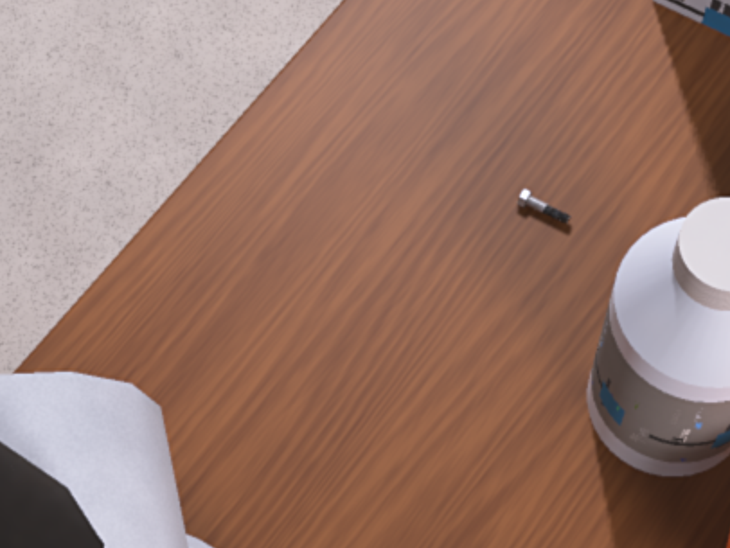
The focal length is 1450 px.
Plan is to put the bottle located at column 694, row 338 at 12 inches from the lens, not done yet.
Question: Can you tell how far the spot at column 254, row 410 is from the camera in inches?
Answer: 20.5 inches.

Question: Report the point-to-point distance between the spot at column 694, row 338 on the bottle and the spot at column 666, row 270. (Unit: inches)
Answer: 0.9 inches.

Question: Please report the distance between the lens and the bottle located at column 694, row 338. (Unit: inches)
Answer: 16.6 inches.

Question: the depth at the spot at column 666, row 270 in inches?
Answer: 16.7 inches.

